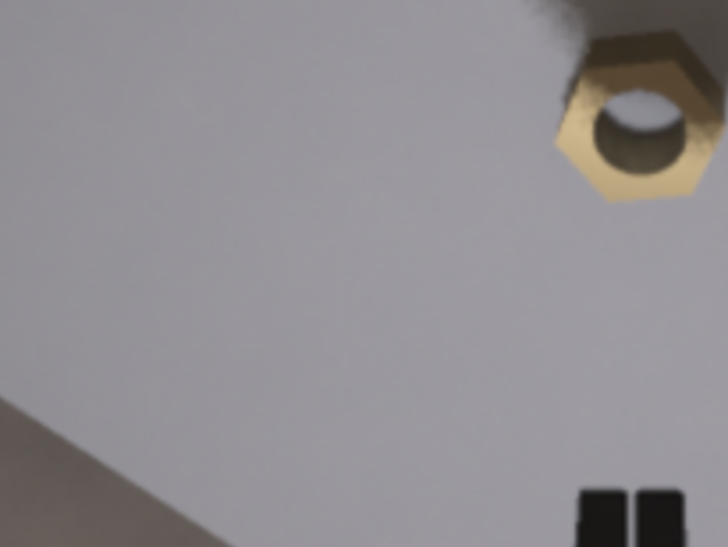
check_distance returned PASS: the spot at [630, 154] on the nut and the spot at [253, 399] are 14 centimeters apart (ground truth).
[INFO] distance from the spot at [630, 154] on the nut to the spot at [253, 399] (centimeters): 14
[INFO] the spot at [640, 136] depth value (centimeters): 21.1
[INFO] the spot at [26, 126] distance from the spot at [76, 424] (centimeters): 10.1
